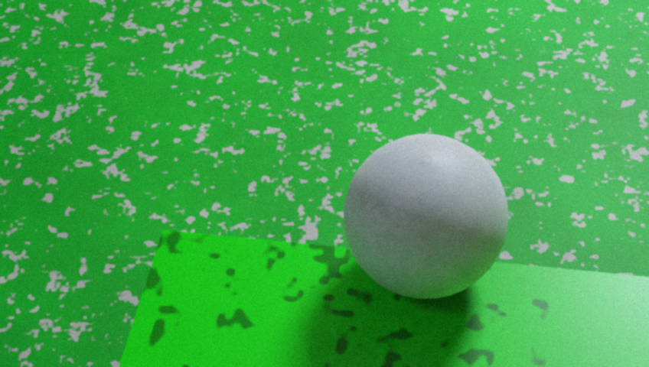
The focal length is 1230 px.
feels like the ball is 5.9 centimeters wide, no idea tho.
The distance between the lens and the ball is 32.7 centimeters.
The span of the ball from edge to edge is 4.6 centimeters.
